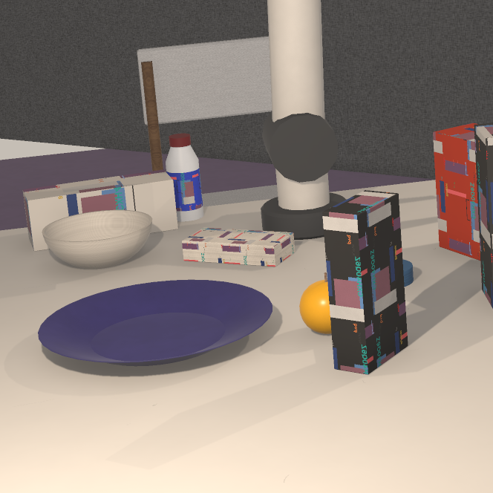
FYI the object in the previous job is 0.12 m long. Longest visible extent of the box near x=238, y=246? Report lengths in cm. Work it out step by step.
Depth: about 185.5 cm
Opposite edges: (182, 243), (294, 250)
Size in the image = sqrt((294 - 182)^2 + (250 - 243)^2) = 112 px
Focal length: about 1450 px
Physical size = depth * size in the image / focal length = 185.5 * 112 / 1450 = 14.3 cm
